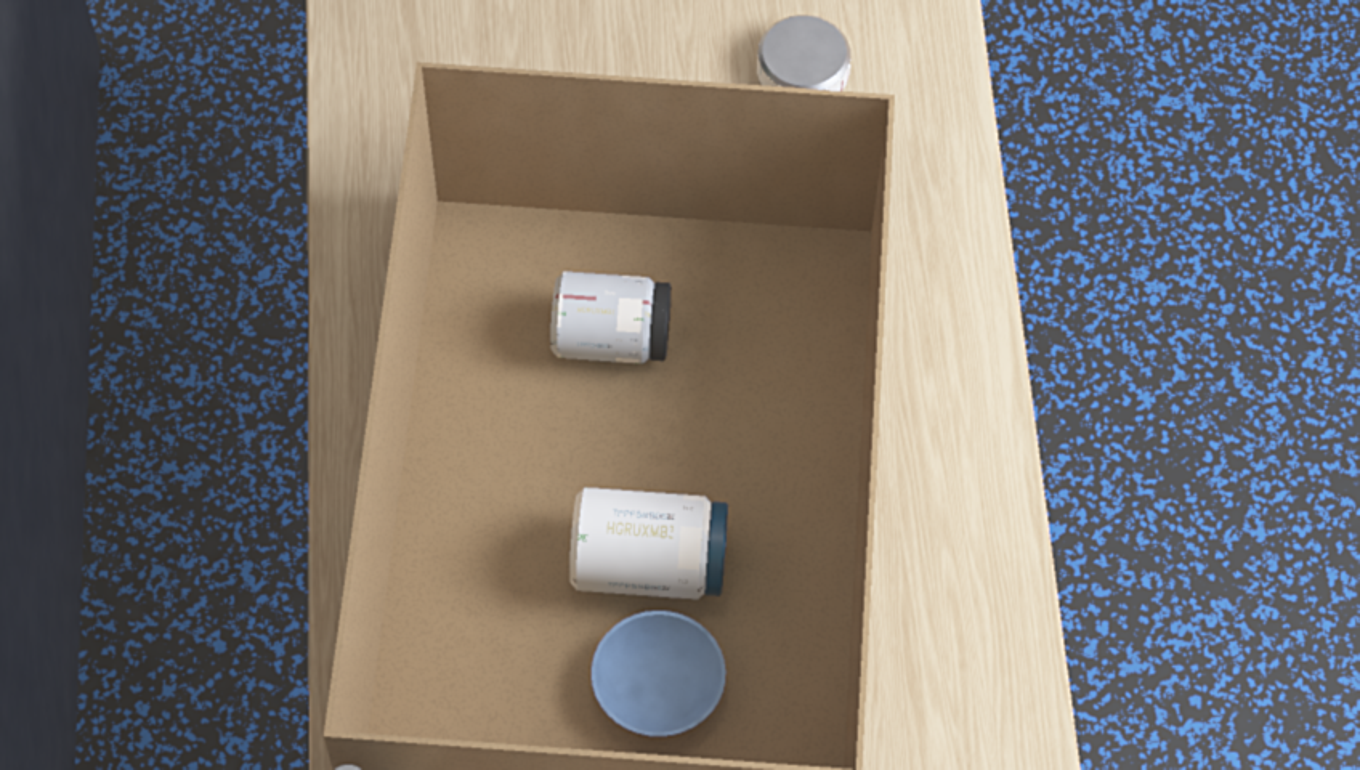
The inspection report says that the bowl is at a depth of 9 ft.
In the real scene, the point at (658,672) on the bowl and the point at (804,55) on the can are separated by 2 ft, point to point.
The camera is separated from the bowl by 9 ft.
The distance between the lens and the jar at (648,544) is 9 ft.
